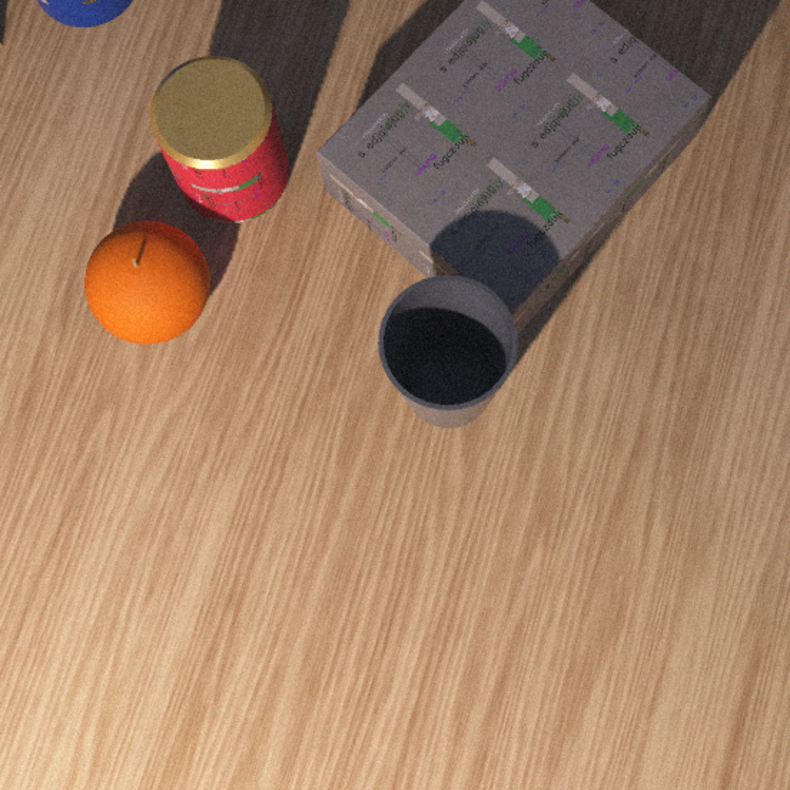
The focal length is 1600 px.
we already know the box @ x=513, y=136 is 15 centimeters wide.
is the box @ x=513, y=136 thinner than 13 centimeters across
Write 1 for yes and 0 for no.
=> 0
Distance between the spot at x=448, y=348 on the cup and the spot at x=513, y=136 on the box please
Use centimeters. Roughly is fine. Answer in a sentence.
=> Taking depth into account, the spot at x=448, y=348 on the cup and the spot at x=513, y=136 on the box are 11 centimeters apart.
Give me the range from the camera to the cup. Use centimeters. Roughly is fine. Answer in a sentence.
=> Relative to the camera, the cup sits at a depth of 77 centimeters.
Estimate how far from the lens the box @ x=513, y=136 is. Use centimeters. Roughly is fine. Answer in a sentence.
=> Measured from the camera, the box @ x=513, y=136 is 74 centimeters away.
